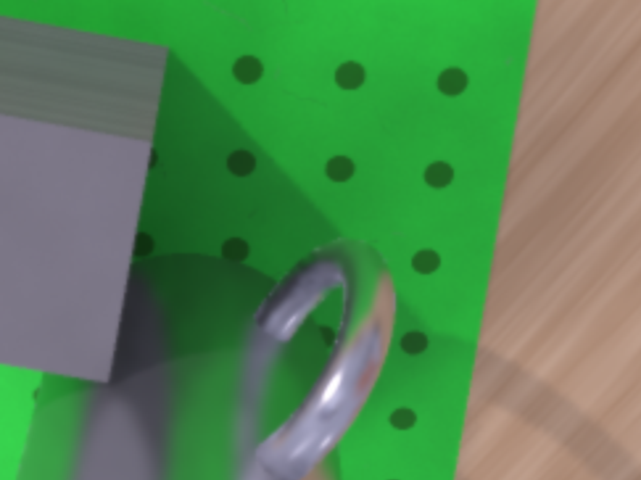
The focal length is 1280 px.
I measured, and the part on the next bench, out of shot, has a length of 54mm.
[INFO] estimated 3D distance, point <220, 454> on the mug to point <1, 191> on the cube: 65mm.
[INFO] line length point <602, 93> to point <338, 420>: 107mm.
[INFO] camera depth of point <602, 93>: 295mm.
